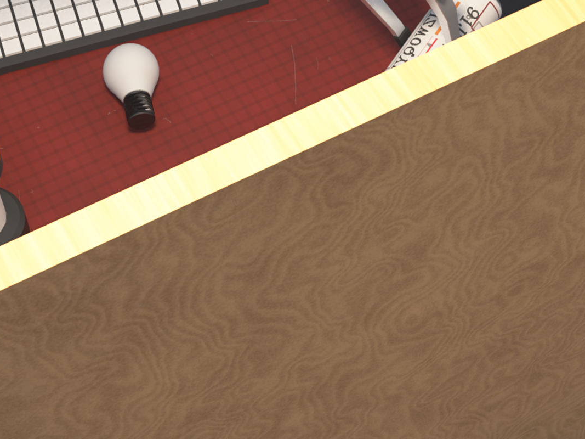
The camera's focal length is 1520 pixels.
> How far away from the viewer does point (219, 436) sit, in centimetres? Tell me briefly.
88.4 cm.
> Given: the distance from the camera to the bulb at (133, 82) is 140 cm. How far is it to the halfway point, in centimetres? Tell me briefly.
It works out to 70 cm.
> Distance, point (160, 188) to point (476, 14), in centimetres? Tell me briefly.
Straight line: 68.2 cm.
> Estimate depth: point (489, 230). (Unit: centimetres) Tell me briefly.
The depth is 87.1 cm.
